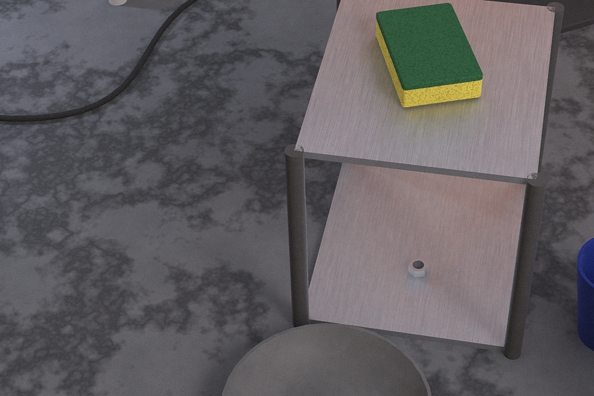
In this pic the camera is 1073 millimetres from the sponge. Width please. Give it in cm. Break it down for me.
Distance from the camera ≈ 107.3 cm, as given
Edge pixels: (385, 60), (471, 48)
Span in pixels = √((471 - 385)² + (60 - 48)²) = 87 px
Focal length ≈ 1280 px
True span = distance from the camera × span in pixels / focal length = 107.3 × 87 / 1280 = 7.3 cm
